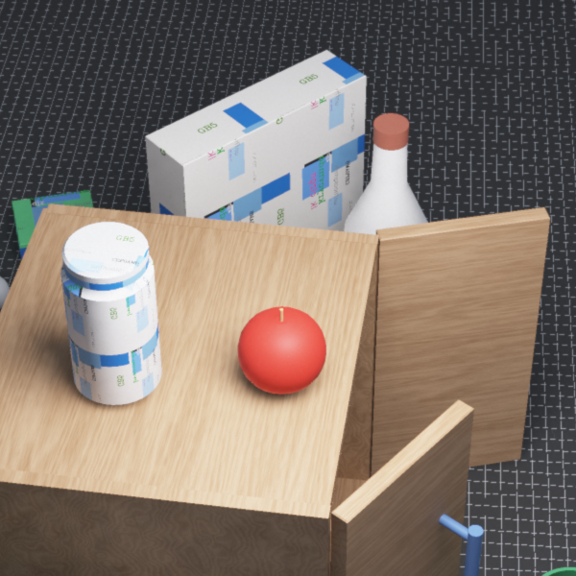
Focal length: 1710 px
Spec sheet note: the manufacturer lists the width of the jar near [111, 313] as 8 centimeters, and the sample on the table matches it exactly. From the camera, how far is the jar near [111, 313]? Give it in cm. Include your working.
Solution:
Actual size ~ 8.0 cm (as stated)
Endpoints: (66, 319), (155, 307)
Apparent size = sqrt((155 - 66)**2 + (319 - 307)**2) = 90 px
Distance from the camera = focal length * actual size / apparent size = 1710 * 8.0 / 90 = 152.0 cm
